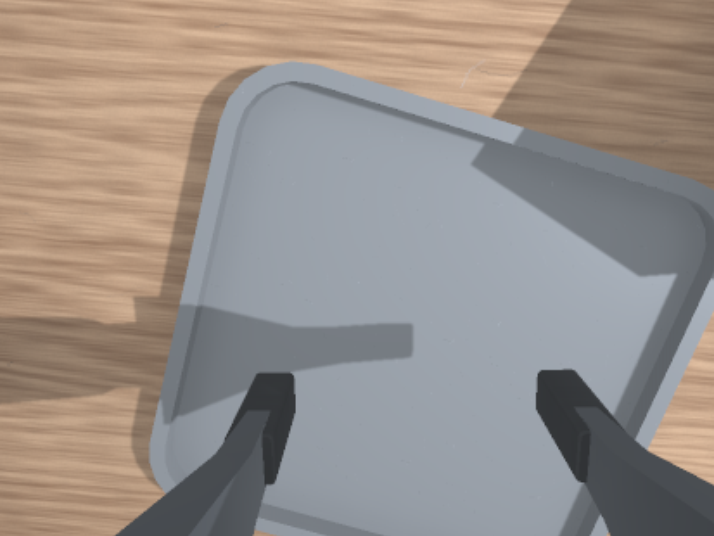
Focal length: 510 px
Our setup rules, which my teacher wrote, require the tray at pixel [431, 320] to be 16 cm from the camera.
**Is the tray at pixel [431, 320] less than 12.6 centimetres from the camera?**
No

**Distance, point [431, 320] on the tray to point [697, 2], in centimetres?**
13.1 centimetres

